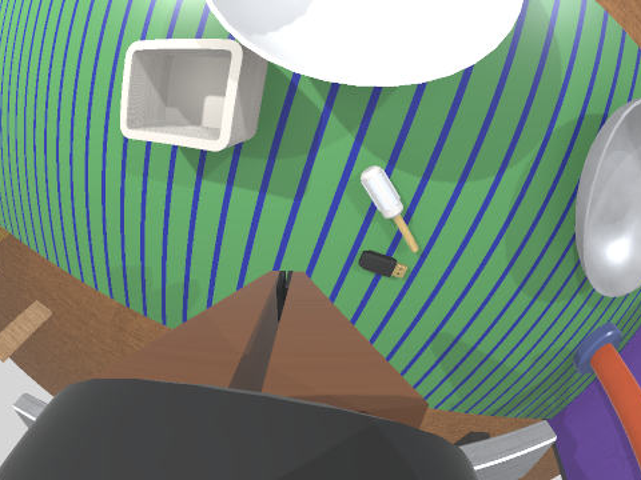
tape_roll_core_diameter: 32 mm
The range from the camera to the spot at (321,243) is 260 mm.
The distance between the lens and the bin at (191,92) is 208 mm.
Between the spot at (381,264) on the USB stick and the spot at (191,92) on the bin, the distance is 220 mm.
